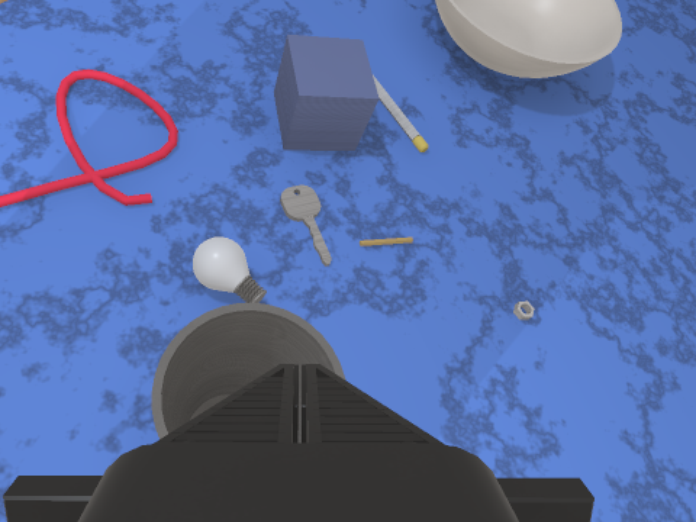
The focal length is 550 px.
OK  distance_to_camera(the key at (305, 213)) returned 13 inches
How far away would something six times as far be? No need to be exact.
78 inches
